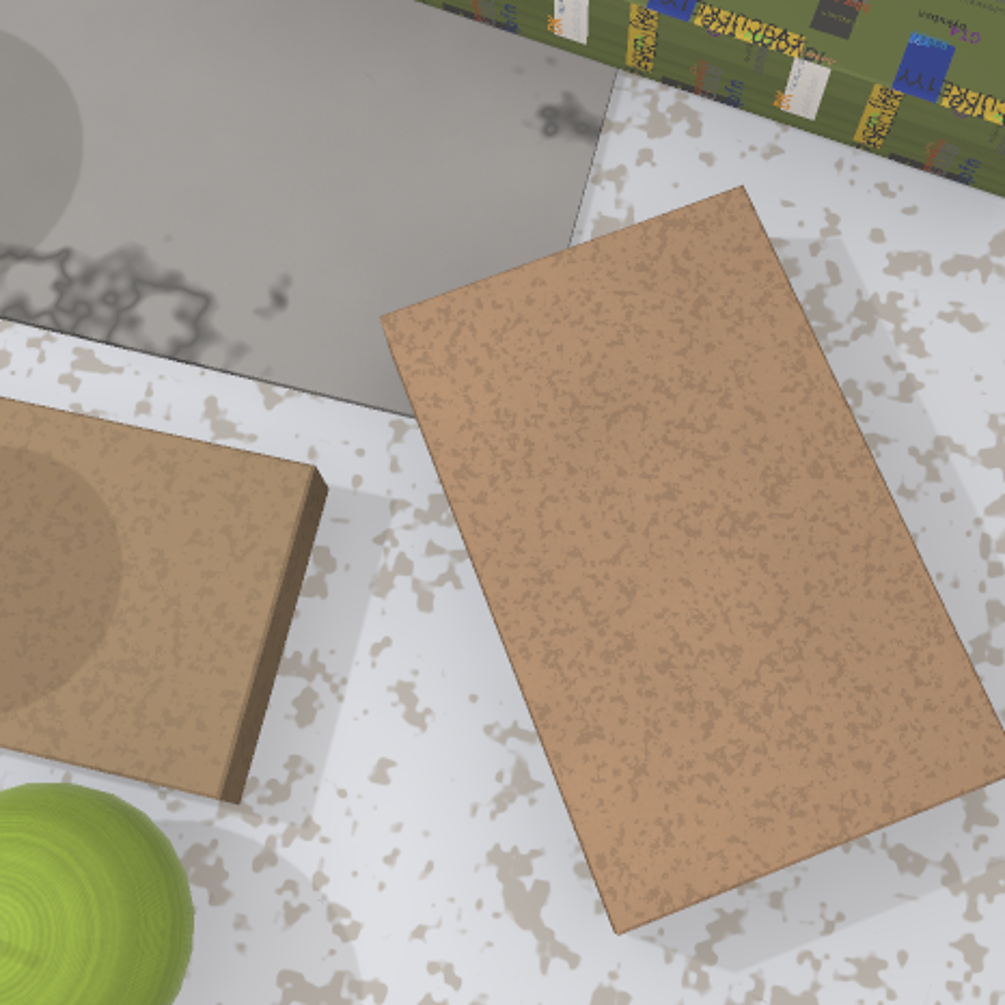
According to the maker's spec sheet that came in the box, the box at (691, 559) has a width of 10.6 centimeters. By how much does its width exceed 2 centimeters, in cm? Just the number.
8.6

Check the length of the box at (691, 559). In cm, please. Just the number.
16.8

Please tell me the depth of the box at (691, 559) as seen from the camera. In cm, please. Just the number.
33.9

